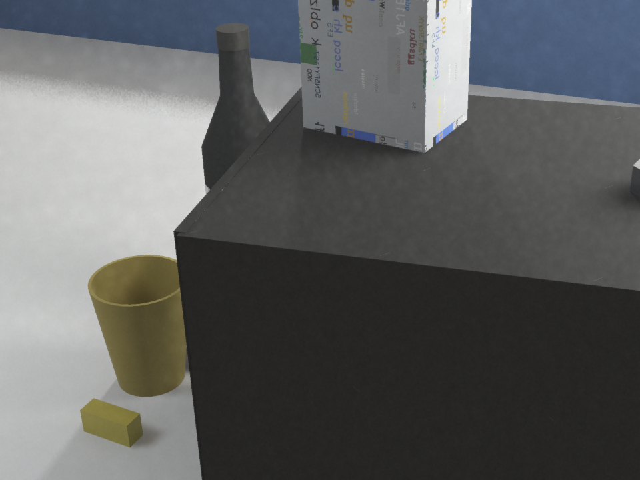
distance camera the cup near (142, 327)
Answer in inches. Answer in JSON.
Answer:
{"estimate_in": 35.3}
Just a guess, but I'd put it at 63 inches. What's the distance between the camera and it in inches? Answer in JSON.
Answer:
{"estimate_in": 35.3}
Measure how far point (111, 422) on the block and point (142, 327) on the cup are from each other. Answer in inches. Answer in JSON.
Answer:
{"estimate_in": 3.3}
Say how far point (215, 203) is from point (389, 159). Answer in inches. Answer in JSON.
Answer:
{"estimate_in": 4.7}
